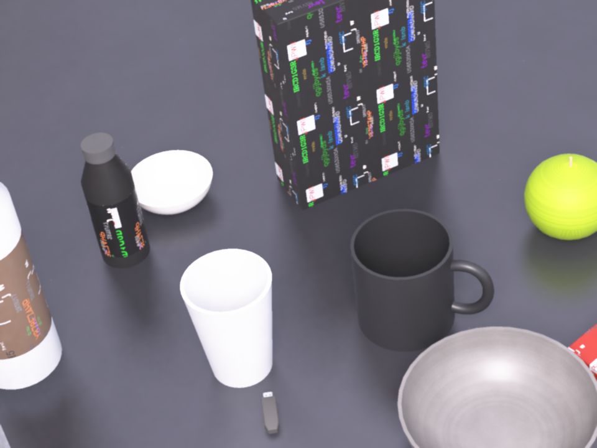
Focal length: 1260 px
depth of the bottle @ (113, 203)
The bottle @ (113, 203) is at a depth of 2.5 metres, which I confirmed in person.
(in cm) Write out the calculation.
Distance from the camera ~ 250.0 cm (as stated)
Answer: 250.0 cm
